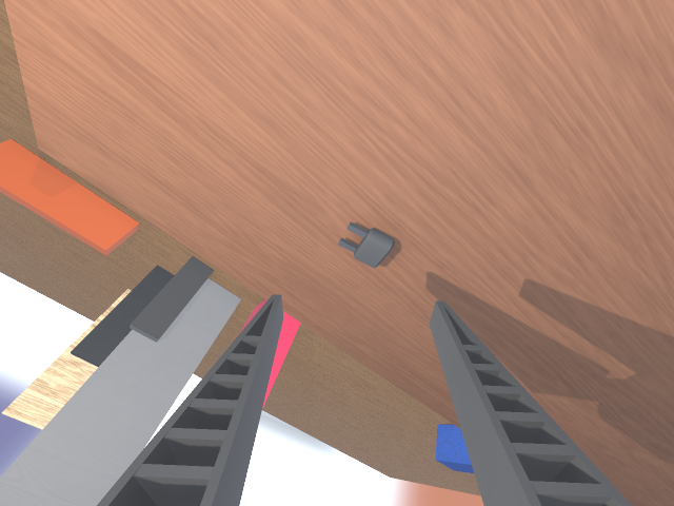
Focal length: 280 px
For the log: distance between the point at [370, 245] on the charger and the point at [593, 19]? 17 cm.
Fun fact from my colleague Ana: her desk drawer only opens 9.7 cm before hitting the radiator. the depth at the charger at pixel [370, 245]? 23.5 cm.
